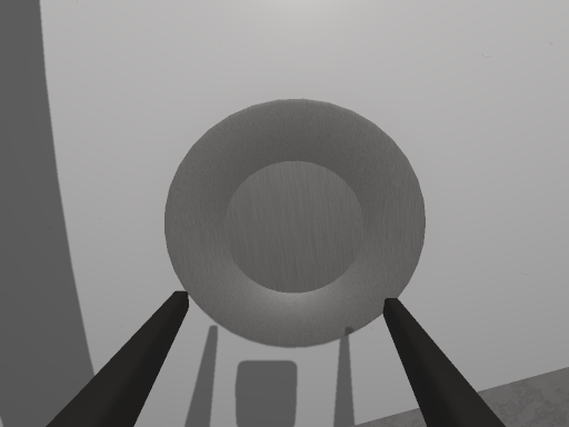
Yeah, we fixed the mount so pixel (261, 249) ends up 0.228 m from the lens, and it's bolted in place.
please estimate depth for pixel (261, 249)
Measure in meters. 0.228 m.
